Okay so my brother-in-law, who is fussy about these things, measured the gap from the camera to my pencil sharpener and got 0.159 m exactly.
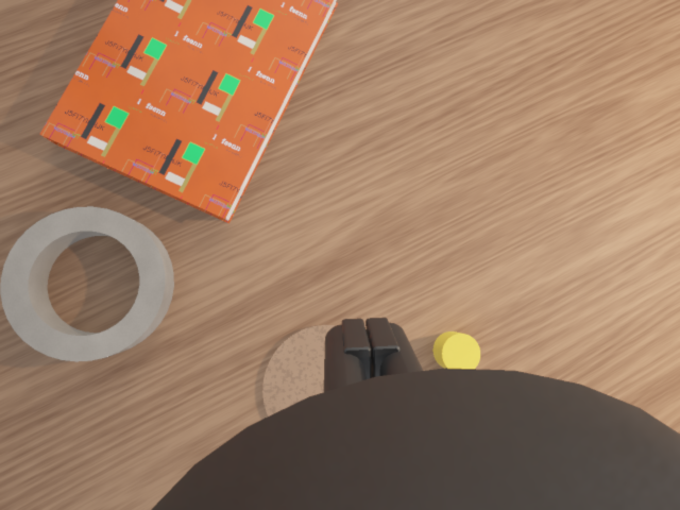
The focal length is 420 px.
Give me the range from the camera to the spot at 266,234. It's 0.345 m away.
